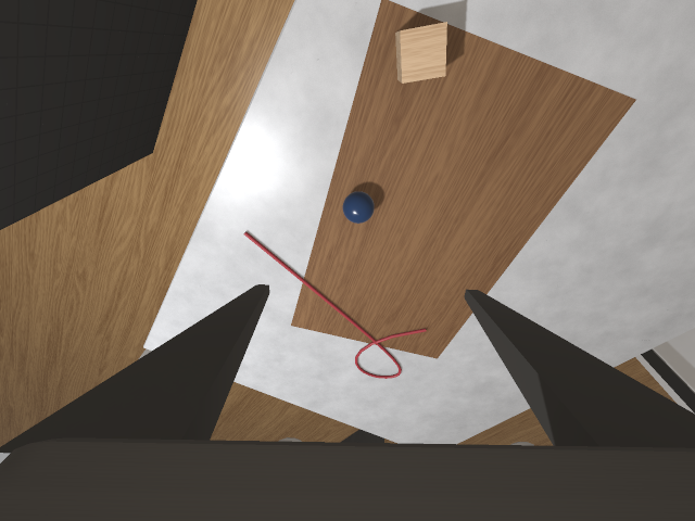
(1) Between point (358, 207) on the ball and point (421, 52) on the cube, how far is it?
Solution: ~162 mm.
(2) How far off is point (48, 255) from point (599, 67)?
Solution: ~1857 mm.
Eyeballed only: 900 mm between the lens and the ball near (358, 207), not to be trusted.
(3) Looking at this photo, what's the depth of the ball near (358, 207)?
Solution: ~359 mm.
